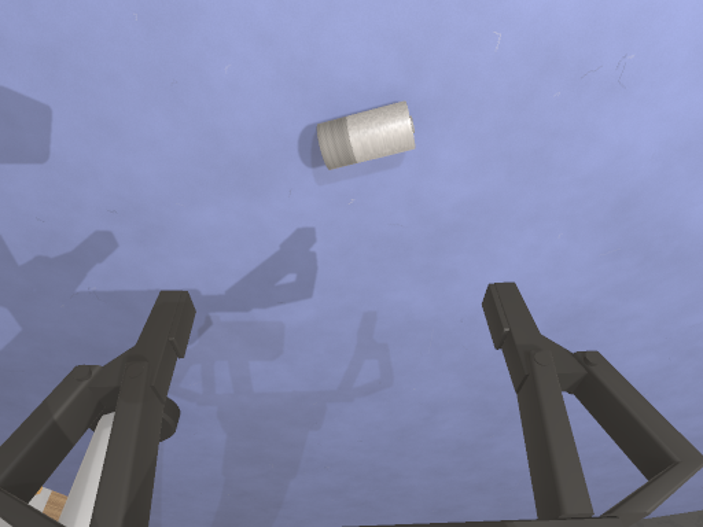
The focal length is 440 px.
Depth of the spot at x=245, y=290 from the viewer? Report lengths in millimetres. 349 millimeters.
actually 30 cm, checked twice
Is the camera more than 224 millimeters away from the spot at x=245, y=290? Yes.
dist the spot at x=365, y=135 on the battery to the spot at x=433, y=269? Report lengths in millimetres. 118 millimeters.
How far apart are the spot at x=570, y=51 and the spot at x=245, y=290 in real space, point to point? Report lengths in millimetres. 228 millimeters.
